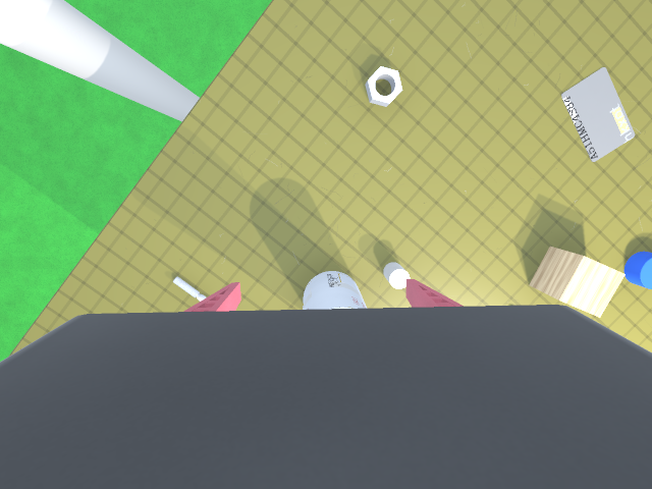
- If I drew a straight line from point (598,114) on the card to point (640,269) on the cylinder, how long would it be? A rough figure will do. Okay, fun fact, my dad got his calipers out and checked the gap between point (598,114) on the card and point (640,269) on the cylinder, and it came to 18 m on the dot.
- 18 m can't be right. It looks like about 18 centimetres.
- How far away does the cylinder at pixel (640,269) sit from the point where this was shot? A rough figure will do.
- About 40 centimetres
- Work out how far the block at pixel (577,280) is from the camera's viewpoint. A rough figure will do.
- About 37 centimetres
